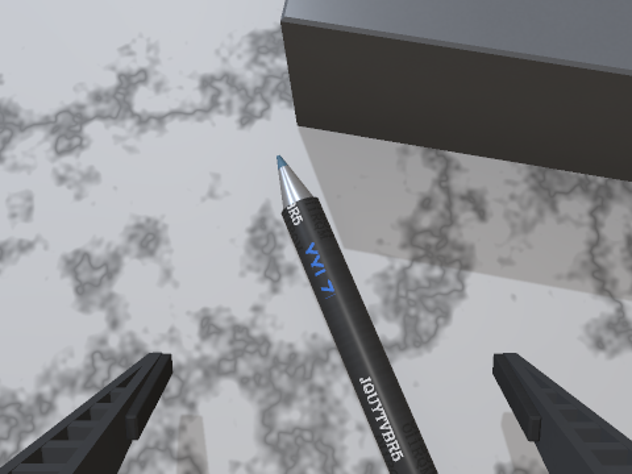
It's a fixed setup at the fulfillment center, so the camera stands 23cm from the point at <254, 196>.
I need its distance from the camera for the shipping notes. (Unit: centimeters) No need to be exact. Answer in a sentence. It's 23cm away.
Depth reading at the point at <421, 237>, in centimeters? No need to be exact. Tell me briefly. Depth: 22cm.
